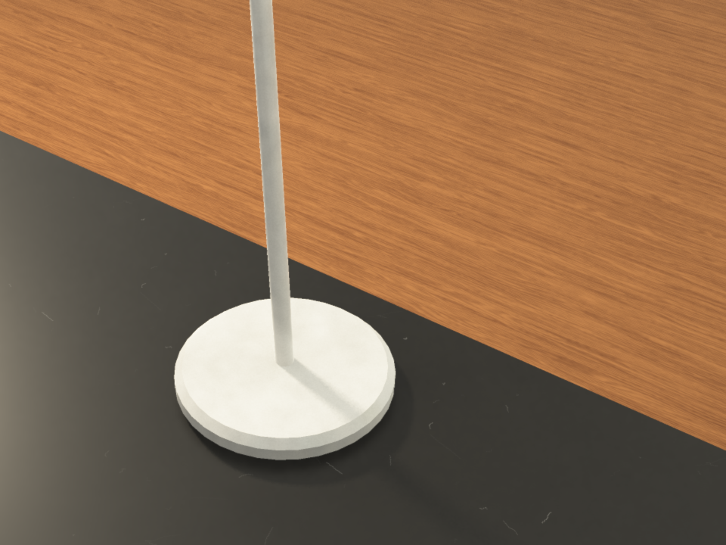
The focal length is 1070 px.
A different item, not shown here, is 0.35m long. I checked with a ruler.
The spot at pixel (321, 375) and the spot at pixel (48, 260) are 0.24m apart.
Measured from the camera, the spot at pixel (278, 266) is 0.64m away.
